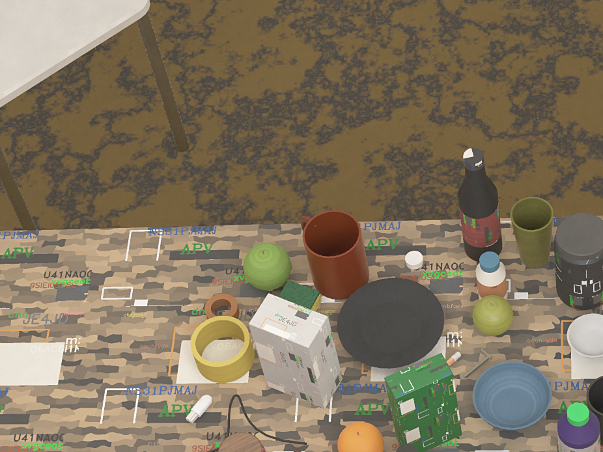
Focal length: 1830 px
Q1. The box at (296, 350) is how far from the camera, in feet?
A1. 8.6 feet

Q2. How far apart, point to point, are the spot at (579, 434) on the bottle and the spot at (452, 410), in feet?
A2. 0.6 feet

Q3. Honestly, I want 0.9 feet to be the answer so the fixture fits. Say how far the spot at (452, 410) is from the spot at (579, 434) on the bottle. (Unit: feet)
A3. 0.6 feet

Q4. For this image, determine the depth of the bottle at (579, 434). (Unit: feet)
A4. 8.3 feet

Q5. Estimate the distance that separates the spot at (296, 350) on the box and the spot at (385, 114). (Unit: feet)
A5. 4.5 feet

